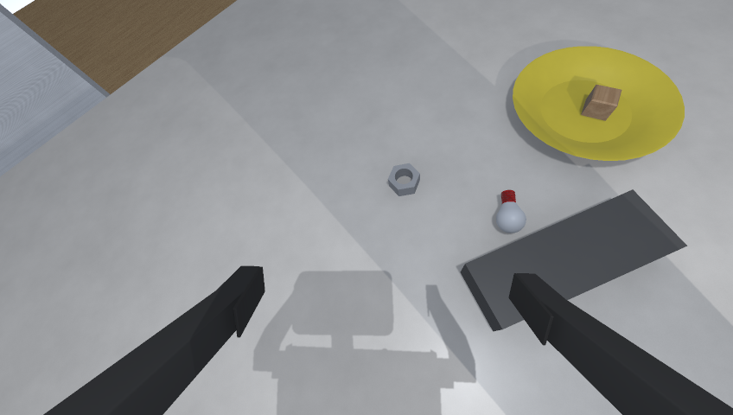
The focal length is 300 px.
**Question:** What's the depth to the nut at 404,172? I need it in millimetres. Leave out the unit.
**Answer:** 353

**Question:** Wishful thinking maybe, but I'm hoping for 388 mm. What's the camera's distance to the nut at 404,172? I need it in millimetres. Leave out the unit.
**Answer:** 353

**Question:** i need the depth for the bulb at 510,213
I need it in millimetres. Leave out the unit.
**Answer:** 293

